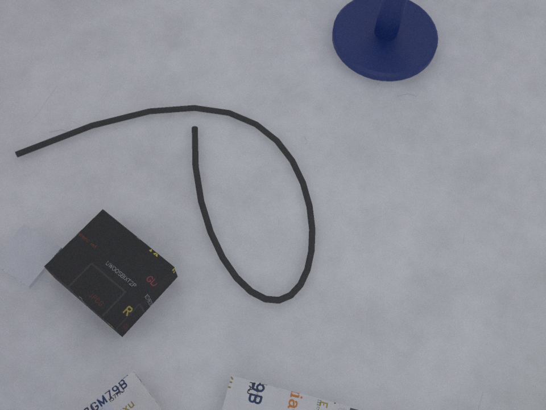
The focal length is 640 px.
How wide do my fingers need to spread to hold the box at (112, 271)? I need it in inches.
Just about 3.8 inches.

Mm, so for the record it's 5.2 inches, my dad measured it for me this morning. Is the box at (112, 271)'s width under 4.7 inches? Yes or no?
no

